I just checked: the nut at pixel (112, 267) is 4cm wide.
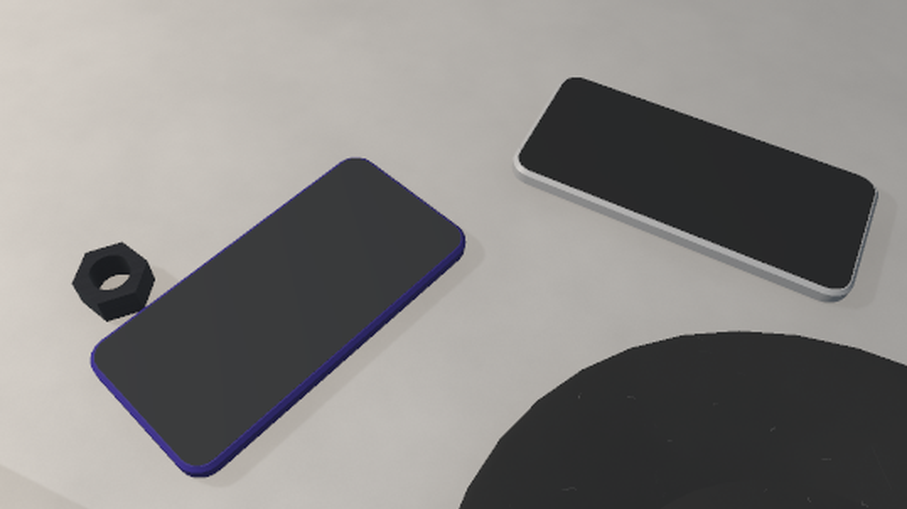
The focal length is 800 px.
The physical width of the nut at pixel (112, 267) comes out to 4cm.
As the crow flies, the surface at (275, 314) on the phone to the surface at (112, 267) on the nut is 10cm.
